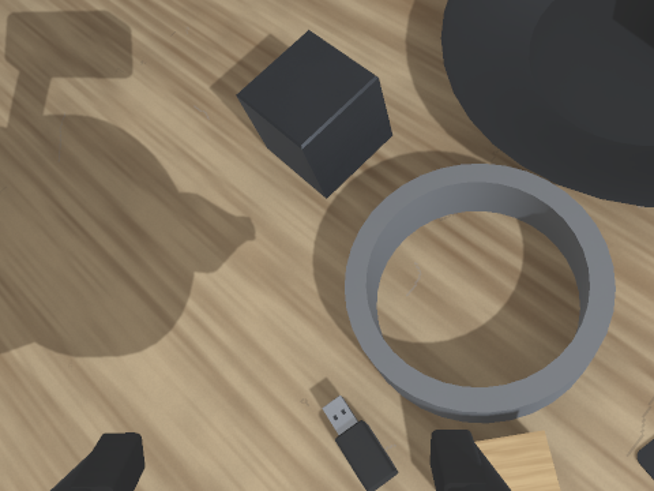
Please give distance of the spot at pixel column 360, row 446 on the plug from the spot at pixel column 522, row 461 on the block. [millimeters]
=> 54 millimetres
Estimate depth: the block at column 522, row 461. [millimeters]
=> 180 millimetres
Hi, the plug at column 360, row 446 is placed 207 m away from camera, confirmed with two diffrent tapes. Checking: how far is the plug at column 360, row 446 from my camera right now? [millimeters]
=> Roughly 207 millimetres. The 207 m figure must have the wrong number or unit.
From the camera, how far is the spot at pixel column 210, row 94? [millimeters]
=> 305 millimetres
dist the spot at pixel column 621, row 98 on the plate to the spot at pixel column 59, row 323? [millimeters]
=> 259 millimetres
